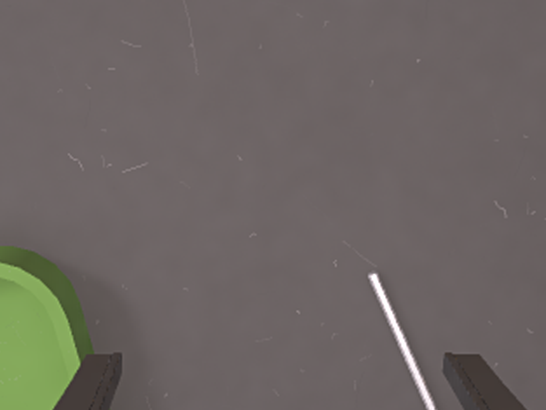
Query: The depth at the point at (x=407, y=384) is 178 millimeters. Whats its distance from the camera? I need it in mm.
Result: 178 millimeters
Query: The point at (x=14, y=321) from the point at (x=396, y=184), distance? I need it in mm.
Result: around 111 millimeters
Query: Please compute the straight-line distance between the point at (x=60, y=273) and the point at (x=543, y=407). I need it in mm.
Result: around 142 millimeters
